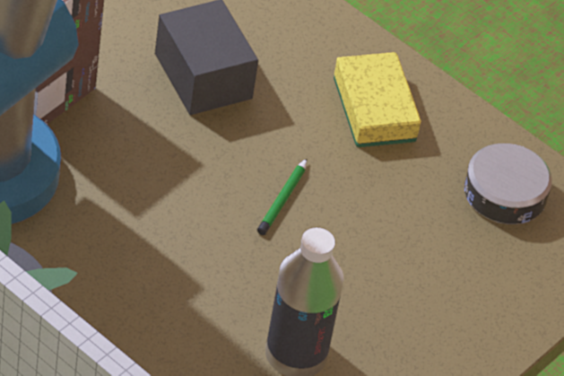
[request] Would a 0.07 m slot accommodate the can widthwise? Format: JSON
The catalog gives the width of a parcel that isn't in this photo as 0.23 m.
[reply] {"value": false}
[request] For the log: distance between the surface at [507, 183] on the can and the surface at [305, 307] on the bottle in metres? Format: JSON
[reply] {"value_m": 0.33}
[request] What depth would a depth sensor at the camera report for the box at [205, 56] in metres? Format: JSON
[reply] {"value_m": 2.78}
